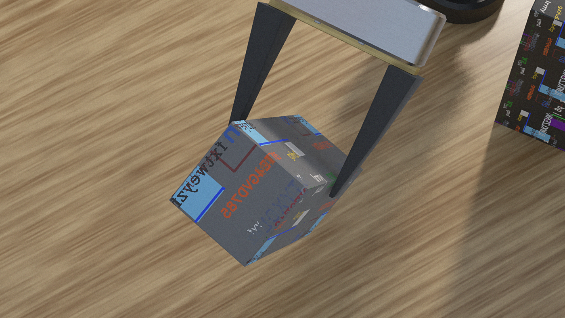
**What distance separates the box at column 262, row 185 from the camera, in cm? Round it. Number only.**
92

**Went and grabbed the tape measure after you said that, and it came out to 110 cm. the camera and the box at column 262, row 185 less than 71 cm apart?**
nope

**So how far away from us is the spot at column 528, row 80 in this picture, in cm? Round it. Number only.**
143

